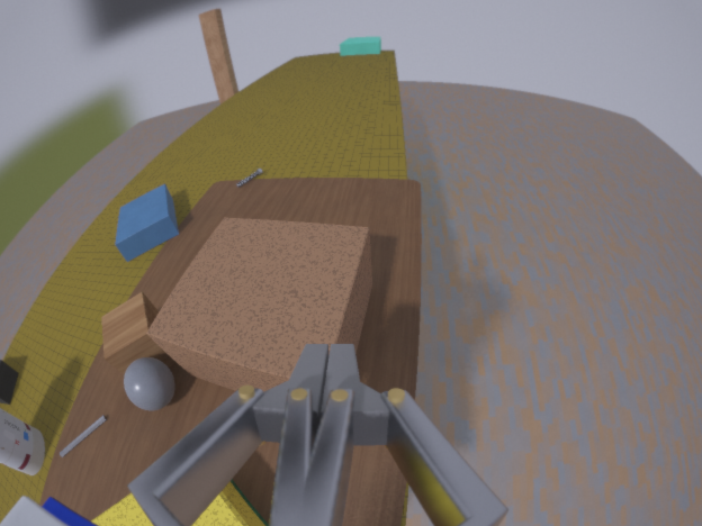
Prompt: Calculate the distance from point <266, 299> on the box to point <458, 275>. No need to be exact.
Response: 125 centimeters

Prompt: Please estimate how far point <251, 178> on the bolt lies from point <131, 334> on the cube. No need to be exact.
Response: 27 centimeters

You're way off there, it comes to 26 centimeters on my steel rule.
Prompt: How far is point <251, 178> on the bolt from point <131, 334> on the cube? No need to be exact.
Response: 26 centimeters

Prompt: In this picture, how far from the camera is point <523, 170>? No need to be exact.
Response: 183 centimeters

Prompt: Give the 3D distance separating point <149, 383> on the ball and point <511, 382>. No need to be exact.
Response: 106 centimeters

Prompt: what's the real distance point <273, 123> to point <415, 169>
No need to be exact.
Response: 150 centimeters

